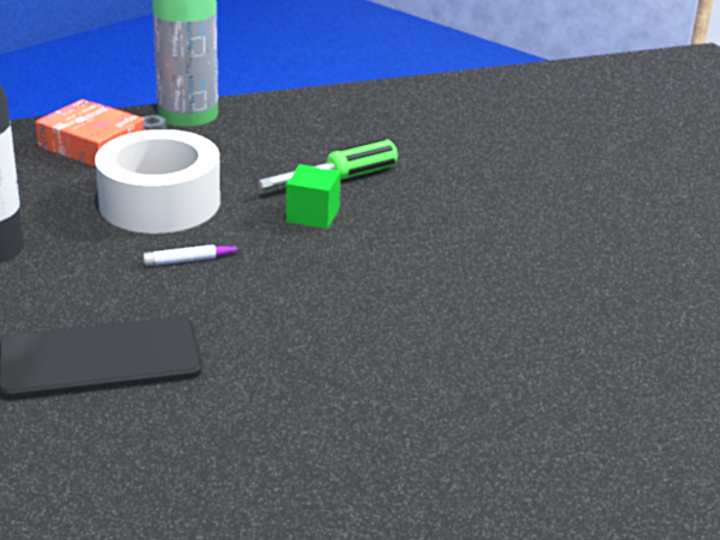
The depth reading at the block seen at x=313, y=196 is 95.4 centimeters.
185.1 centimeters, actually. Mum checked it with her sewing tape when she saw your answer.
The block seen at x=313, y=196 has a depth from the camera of 185.1 centimeters.
